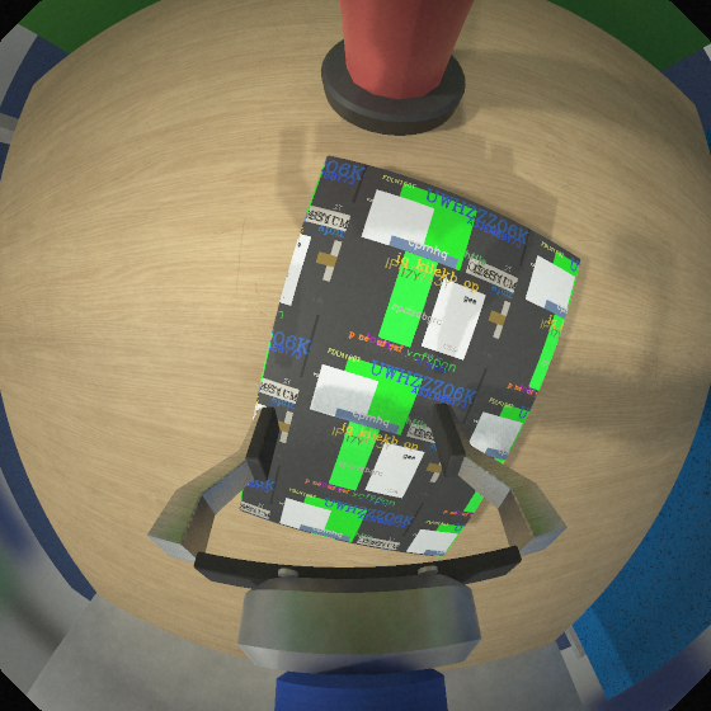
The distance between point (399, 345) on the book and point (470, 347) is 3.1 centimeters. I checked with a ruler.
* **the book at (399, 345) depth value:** 12 centimeters
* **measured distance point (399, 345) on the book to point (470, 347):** 3.1 centimeters
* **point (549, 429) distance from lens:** 15.8 centimeters
